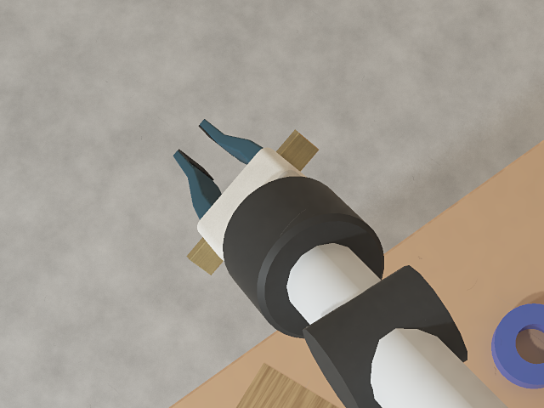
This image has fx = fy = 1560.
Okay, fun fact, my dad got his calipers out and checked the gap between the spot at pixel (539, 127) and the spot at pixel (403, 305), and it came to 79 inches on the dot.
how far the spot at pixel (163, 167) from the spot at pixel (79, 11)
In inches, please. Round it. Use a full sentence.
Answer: Measured in 3D, the distance from the spot at pixel (163, 167) to the spot at pixel (79, 11) is 14 inches.
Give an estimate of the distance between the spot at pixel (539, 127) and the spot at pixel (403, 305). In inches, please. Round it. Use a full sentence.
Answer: The vector from the spot at pixel (539, 127) to the spot at pixel (403, 305) has a length of 79 inches.
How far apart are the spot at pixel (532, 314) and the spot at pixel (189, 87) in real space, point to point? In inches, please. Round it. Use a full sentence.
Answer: In the real scene, the spot at pixel (532, 314) and the spot at pixel (189, 87) are separated by 56 inches, point to point.
